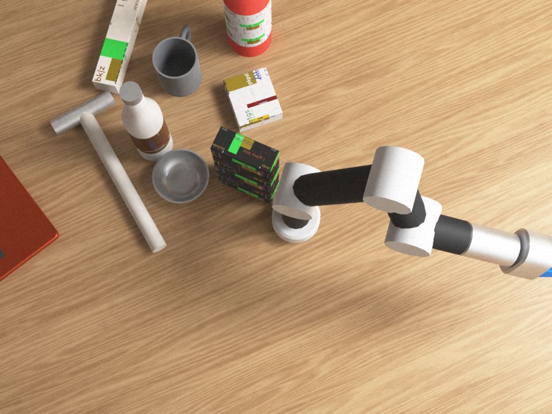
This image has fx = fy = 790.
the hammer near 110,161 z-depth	129 cm.
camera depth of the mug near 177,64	135.4 cm.
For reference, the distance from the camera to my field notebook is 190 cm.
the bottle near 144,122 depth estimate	116.4 cm.
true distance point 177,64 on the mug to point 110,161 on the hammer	20.9 cm.
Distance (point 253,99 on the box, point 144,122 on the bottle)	22.1 cm.
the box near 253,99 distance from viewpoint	131 cm.
